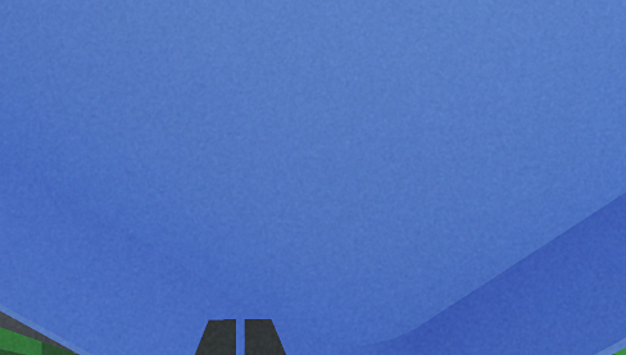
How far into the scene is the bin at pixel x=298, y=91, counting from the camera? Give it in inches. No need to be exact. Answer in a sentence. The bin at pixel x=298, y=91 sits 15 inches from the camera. The answer is 15 inches.
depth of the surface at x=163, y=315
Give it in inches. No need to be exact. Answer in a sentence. It's 17 inches away.
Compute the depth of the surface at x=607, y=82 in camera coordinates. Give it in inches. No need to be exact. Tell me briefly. Depth: 14 inches.
